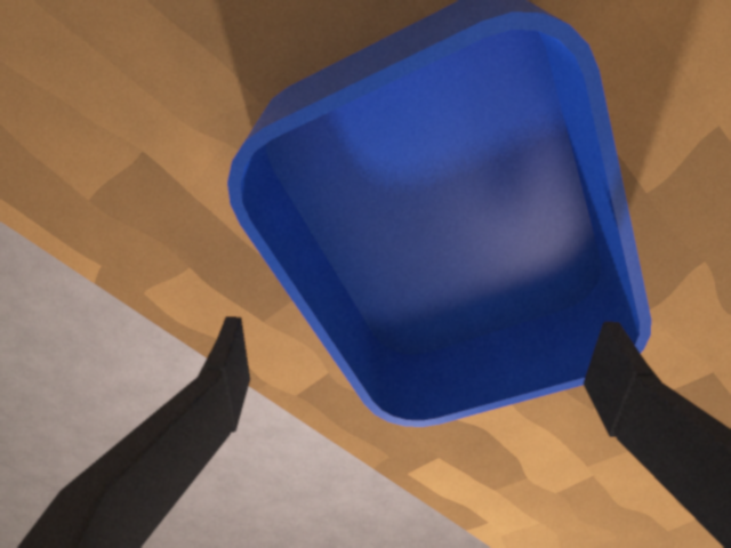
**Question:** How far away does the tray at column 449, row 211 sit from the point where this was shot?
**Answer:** 189mm

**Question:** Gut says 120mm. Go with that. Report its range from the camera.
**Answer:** 189mm

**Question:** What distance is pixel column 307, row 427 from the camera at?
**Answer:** 1242mm

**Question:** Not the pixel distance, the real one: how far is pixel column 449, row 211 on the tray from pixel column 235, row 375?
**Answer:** 97mm

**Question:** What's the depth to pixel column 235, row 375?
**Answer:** 142mm

